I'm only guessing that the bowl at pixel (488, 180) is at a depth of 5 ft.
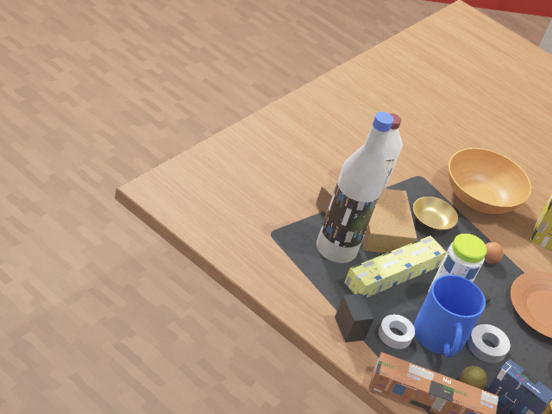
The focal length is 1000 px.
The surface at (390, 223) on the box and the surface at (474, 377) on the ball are 1 ft apart.
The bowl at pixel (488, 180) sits 7 ft from the camera.
